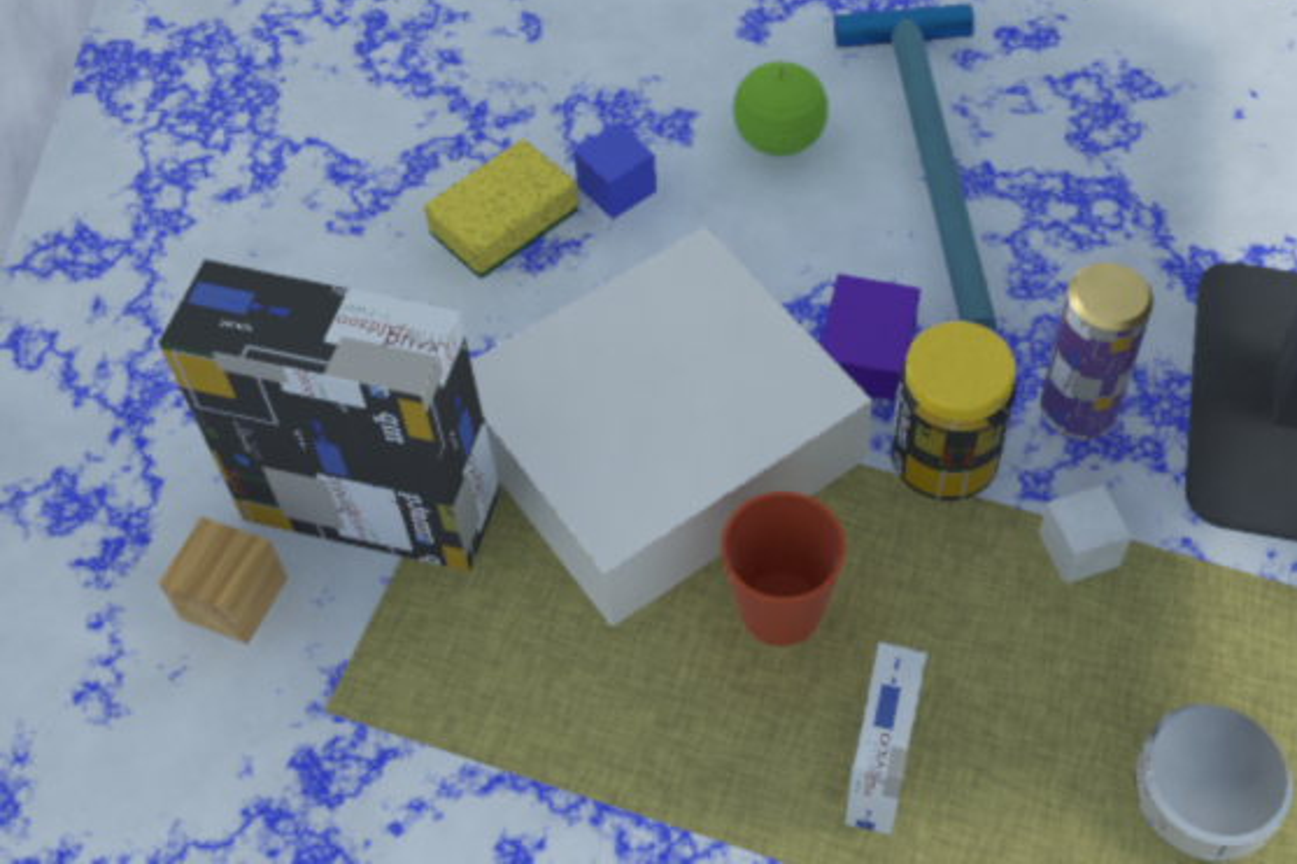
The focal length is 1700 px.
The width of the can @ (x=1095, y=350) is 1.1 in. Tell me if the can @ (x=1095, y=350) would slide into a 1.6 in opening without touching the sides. yes
